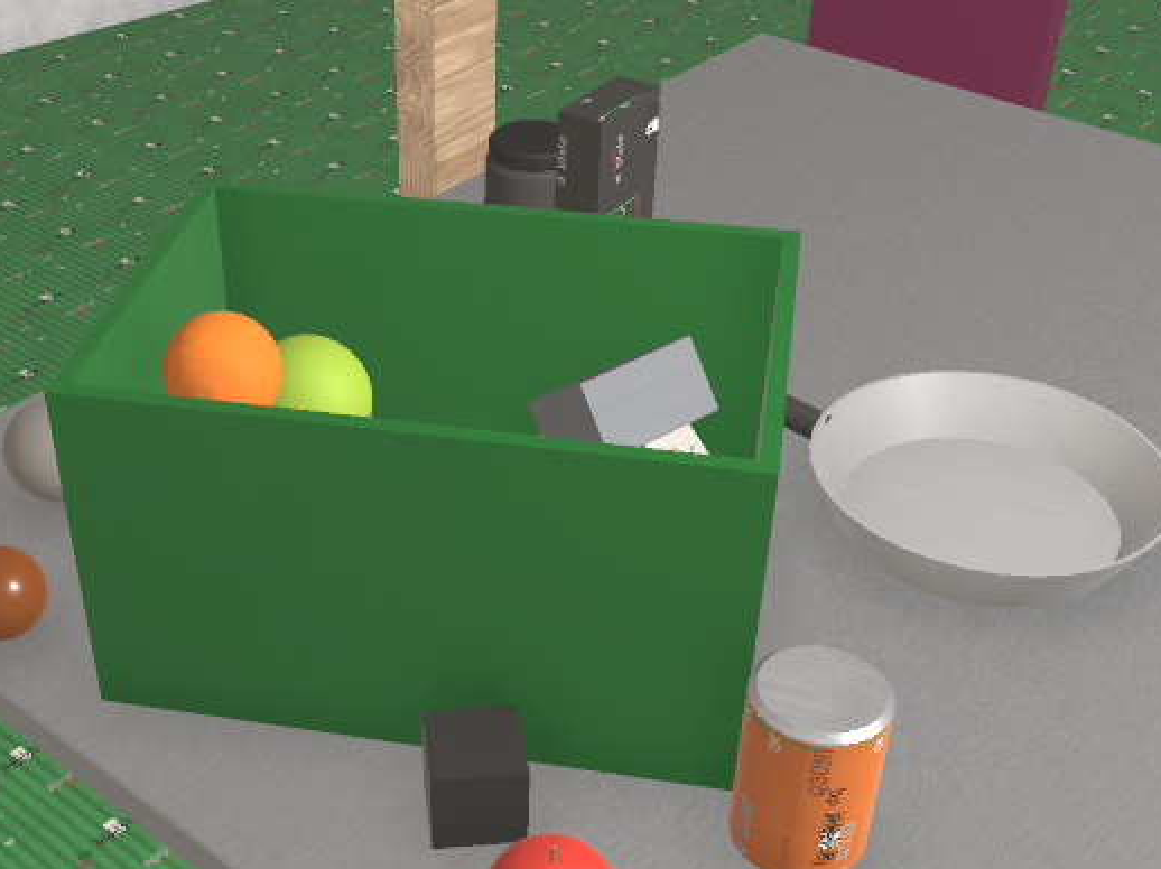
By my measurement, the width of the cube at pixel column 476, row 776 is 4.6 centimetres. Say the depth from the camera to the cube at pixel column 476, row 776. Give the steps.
Physical size ≈ 4.6 cm (from the question)
Opposite edges: (424, 780), (526, 773)
Size in the image = √((526 - 424)² + (780 - 773)²) = 102 px
Focal length ≈ 1640 px
Depth = focal length × physical size / size in the image = 1640 × 4.6 / 102 = 74.0 cm
